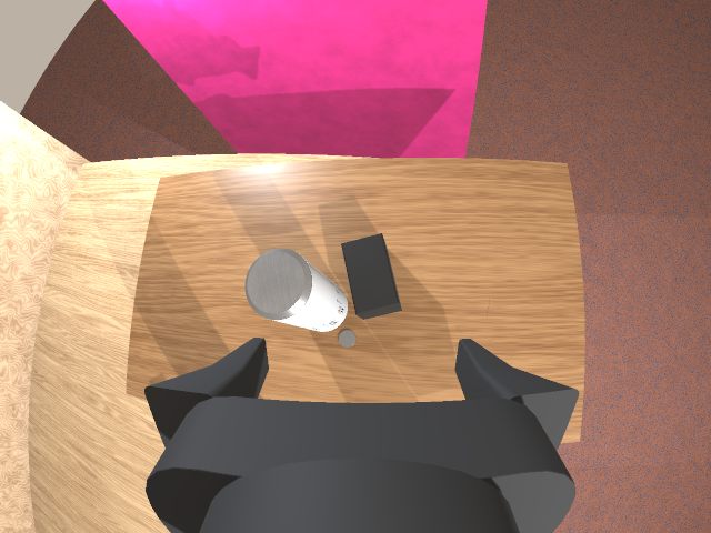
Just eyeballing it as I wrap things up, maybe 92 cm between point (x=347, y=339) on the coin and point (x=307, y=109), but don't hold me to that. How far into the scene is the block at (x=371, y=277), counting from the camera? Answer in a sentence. The depth of the block at (x=371, y=277) is 32.5 cm.
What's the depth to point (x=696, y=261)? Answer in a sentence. The camera is separated from point (x=696, y=261) by 107.7 cm.
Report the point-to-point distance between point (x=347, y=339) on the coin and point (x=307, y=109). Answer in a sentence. Measured point to point, point (x=347, y=339) on the coin and point (x=307, y=109) are 68.4 cm apart.
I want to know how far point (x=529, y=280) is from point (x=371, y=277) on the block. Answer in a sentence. Measured in 3D, the distance from point (x=371, y=277) on the block to point (x=529, y=280) is 16.9 cm.
